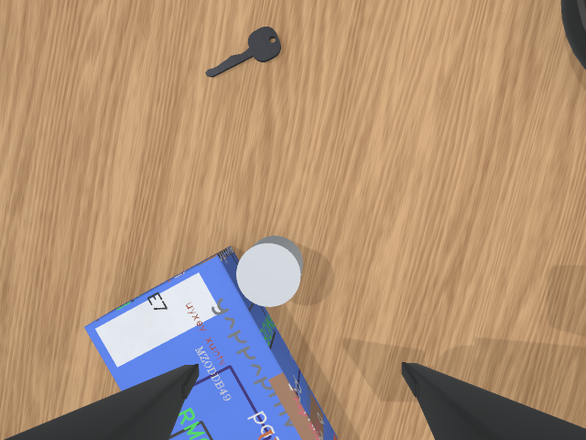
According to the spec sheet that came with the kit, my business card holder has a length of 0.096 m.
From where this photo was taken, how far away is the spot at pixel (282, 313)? about 0.256 m
